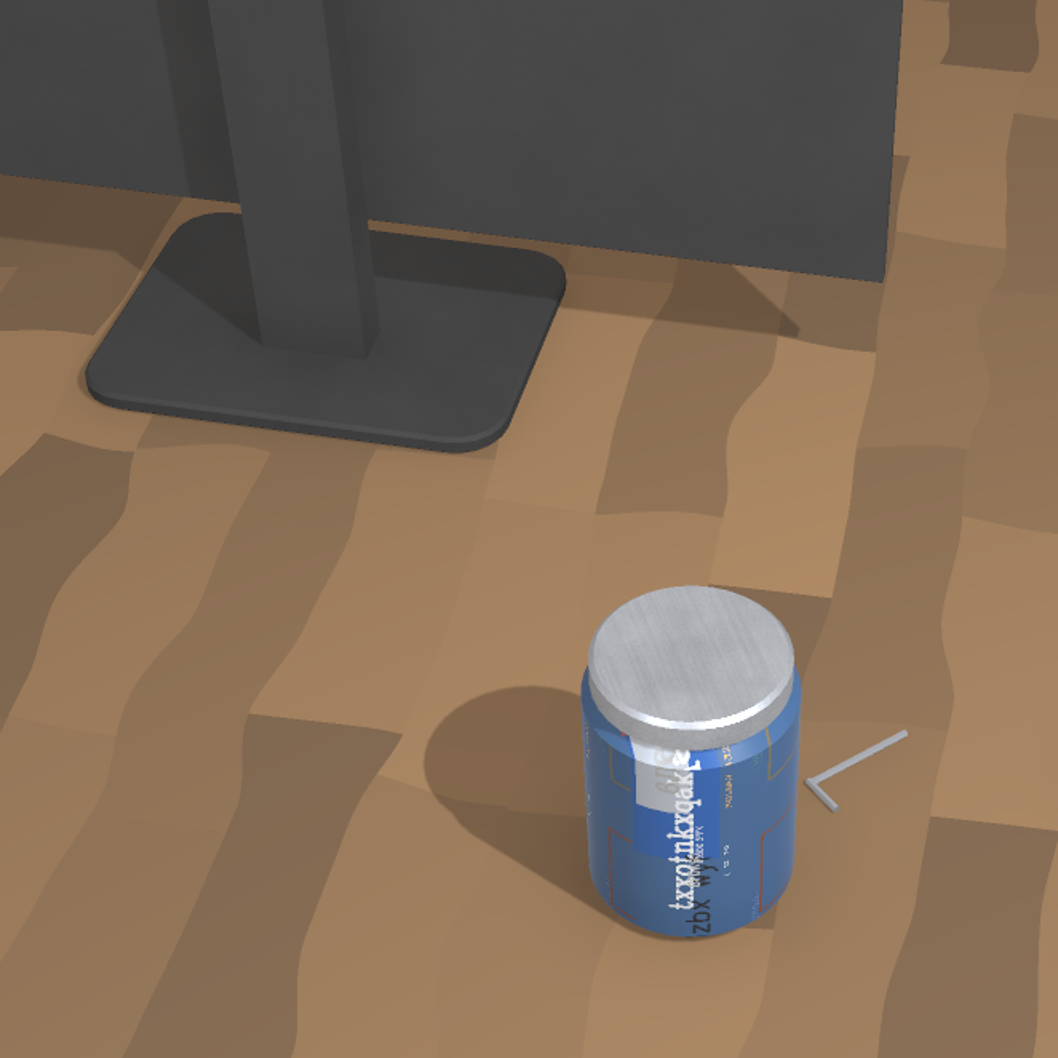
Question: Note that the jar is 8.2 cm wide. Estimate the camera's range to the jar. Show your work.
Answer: True span = 8.2 cm, as given
Opposite edges: (584, 761), (798, 761)
Span in pixels = 798 - 584 = 214 px
Focal length ≈ 2330 px
Depth = focal length * true span / span in pixels = 2330 * 8.2 / 214 = 89.3 cm
